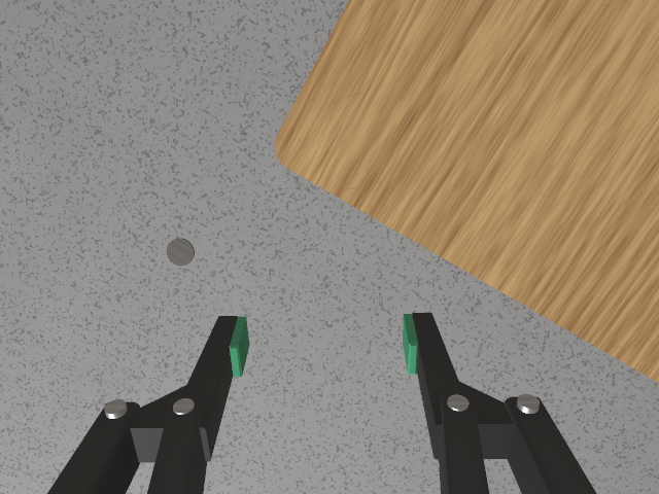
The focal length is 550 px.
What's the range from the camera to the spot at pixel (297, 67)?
That's 35.4 centimeters.
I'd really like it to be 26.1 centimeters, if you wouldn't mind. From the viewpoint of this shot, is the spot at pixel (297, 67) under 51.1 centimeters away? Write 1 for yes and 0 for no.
1
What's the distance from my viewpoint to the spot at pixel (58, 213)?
Roughly 38.7 centimeters from the viewpoint.
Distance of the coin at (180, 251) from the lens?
Roughly 38.2 centimeters.
